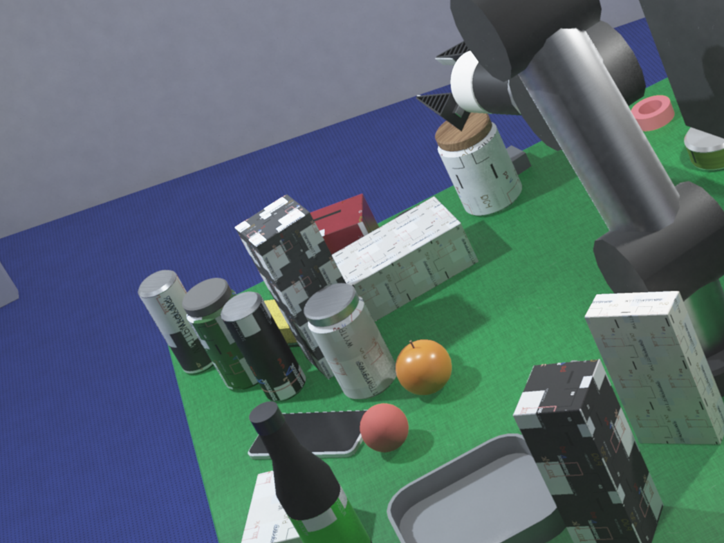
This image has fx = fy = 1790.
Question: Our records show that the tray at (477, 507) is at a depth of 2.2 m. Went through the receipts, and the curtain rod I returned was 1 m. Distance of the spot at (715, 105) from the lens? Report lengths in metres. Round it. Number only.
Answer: 2.4

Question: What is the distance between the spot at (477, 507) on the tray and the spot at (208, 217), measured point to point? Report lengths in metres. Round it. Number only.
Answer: 3.6

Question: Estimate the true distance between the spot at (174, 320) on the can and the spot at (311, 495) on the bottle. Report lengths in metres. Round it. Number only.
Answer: 0.7

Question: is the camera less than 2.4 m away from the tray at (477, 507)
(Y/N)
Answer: Y.

